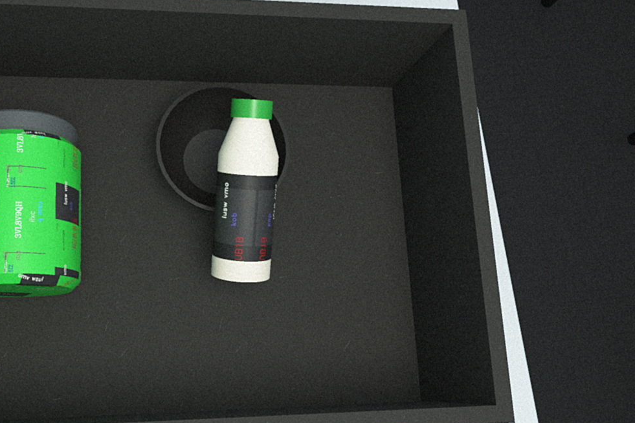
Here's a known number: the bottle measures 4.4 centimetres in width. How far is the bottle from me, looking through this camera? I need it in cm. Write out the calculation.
Actual span = 4.4 cm (your figure)
Opposite edges: (216, 188), (275, 192)
Apparent span = √((275 − 216)² + (192 − 188)²) = 59 px
Focal length ≈ 710 px
Depth = focal length × actual span ÷ apparent span = 710 × 4.4 ÷ 59 = 52.9 cm
